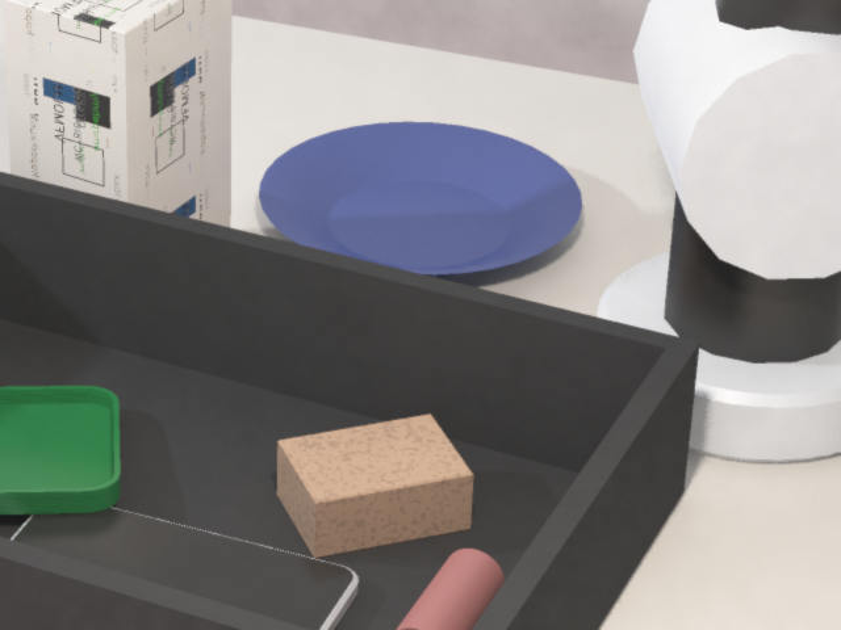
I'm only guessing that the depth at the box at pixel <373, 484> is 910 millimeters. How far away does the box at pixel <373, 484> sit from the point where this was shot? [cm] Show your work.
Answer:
Physical size ≈ 8.0 cm
Edges: (281, 501), (468, 469)
Apparent size = √((468 − 281)² + (501 − 469)²) = 190 px
Focal length ≈ 2750 px
Distance = focal length × physical size / apparent size = 2750 × 8.0 / 190 = 115.8 cm
